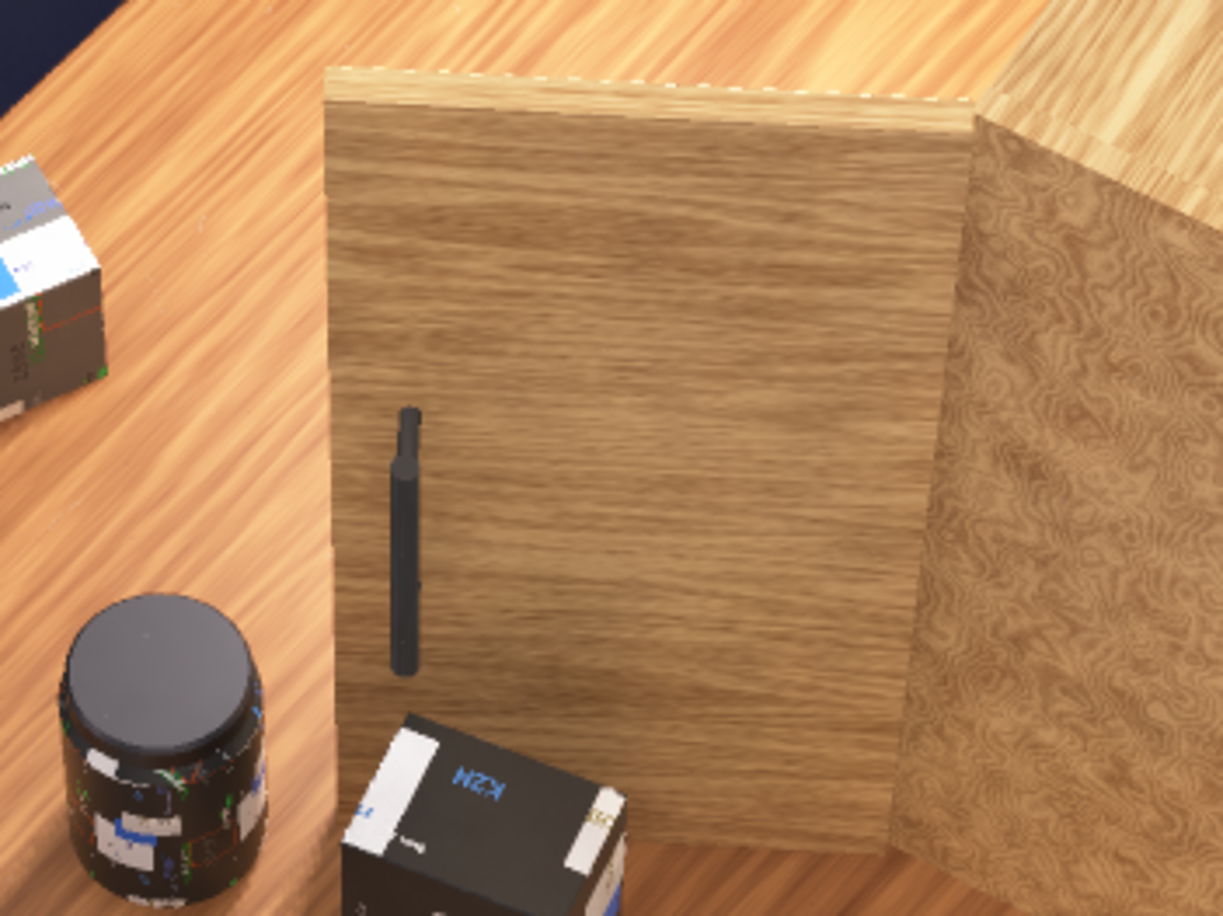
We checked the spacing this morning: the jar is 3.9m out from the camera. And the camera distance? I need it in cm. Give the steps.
Distance = 390.0 cm (your figure)
There's nothing to calculate: the depth is 390.0 cm.
